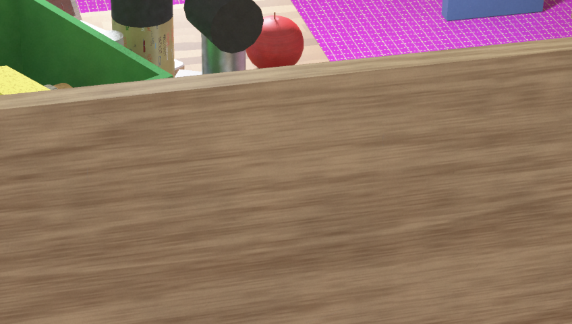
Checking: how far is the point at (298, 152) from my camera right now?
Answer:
98.1 centimeters.
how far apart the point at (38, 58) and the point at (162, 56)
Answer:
Roughly 17.1 centimeters.
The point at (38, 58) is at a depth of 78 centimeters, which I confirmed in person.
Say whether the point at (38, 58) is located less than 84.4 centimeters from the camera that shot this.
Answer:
yes
